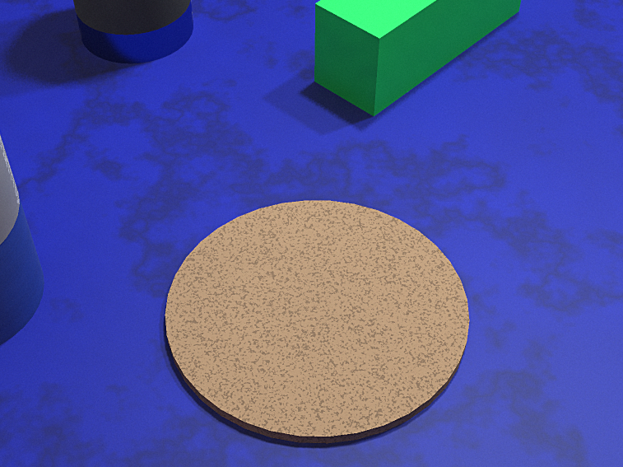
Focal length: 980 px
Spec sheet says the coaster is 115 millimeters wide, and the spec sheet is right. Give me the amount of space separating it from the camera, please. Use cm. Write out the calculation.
True size ≈ 11.5 cm (from the question)
Endpoints: (165, 321), (468, 321)
Size in the image = 468 - 165 = 303 px
Depth = focal length × true size / size in the image = 980 × 11.5 / 303 = 37.2 cm
